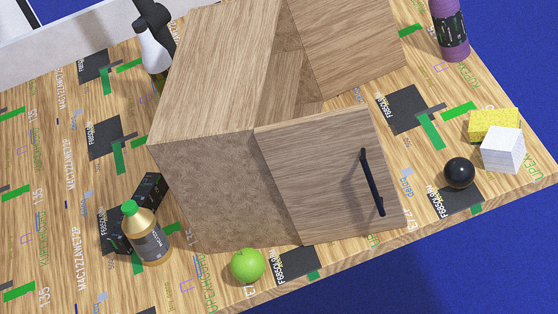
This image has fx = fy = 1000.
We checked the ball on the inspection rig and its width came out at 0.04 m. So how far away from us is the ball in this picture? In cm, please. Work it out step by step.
Real size ≈ 4.0 cm, as given
Opposite edges: (447, 161), (470, 184)
Size in pixels = √((470 − 447)² + (184 − 161)²) = 33 px
Depth = focal length × real size / size in pixels = 1000 × 4.0 / 33 = 121.2 cm
